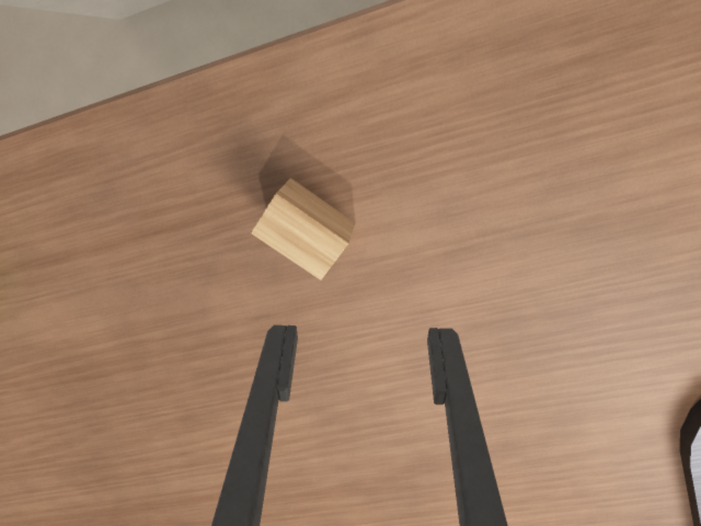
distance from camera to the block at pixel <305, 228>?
191 mm
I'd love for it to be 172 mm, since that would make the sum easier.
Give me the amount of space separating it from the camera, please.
191 mm
